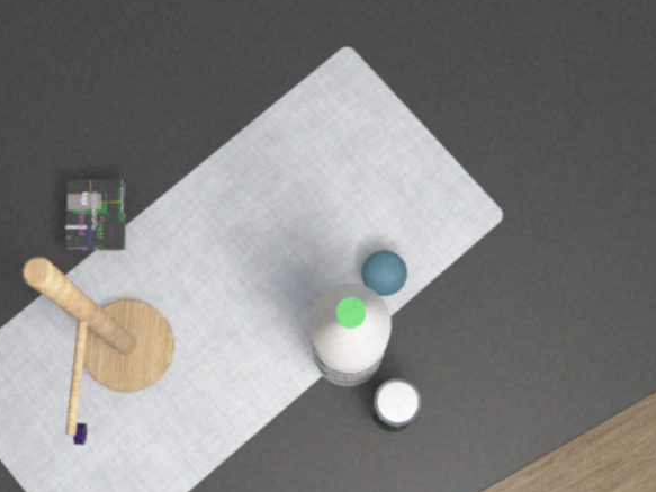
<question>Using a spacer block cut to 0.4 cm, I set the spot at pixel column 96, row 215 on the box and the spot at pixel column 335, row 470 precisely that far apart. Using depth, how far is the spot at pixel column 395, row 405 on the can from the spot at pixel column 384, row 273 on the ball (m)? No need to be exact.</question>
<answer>0.2 m.</answer>
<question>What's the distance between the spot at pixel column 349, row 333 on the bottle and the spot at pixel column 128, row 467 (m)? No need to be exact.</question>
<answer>0.4 m.</answer>
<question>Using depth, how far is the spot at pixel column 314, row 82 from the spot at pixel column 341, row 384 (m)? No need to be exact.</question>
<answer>0.4 m.</answer>
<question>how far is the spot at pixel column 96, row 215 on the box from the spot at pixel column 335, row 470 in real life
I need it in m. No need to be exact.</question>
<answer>That 0.4 cm doesn't fit this picture. I'd estimate 0.4 m.</answer>
